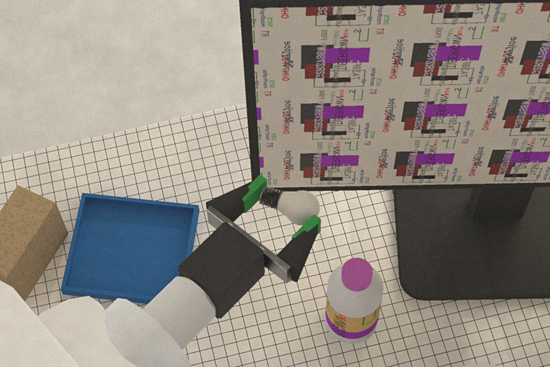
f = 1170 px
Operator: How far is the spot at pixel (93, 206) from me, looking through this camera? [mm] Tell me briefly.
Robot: Somewhere near 1294 millimeters.
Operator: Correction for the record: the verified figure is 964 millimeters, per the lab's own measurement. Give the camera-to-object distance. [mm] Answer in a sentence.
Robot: The answer is 964 millimeters.
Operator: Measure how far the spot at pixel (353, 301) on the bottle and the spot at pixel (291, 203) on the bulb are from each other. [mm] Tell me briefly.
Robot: 161 millimeters
